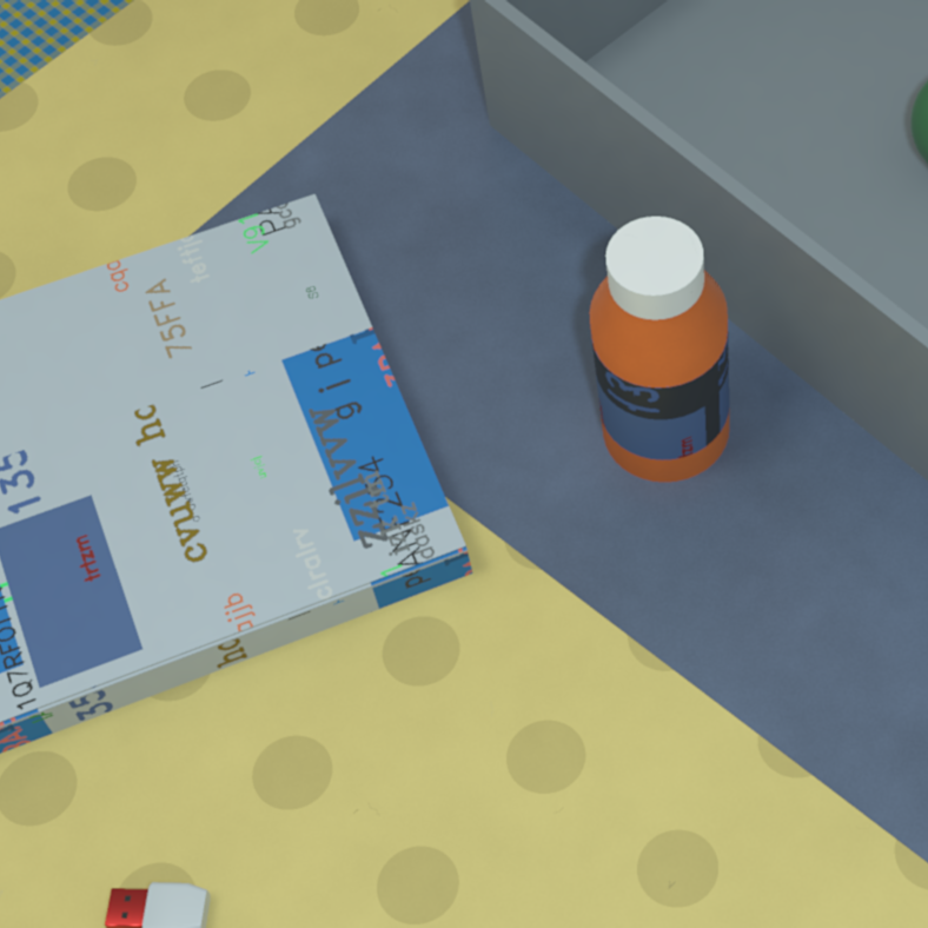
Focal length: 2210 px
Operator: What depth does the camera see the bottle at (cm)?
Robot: 69
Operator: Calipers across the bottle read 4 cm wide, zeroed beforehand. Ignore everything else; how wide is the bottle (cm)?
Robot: 4
